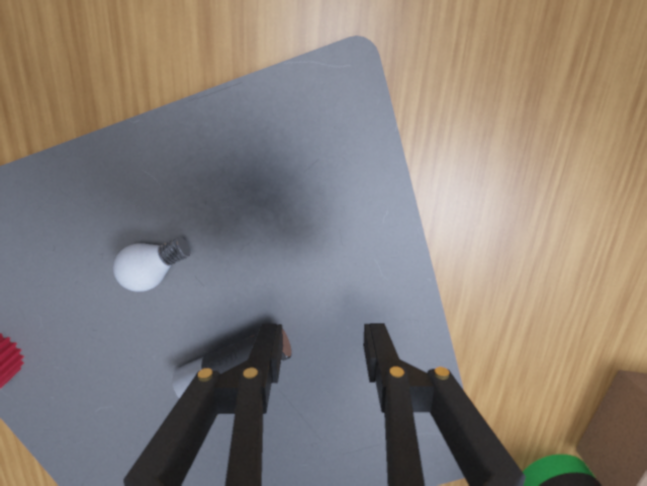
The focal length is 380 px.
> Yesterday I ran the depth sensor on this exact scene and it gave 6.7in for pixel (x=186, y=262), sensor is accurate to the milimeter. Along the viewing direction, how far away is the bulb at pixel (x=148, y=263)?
6in
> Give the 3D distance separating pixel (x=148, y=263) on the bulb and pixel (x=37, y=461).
6in
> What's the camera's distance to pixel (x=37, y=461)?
8.2in
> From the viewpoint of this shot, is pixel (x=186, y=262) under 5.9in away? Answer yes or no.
no
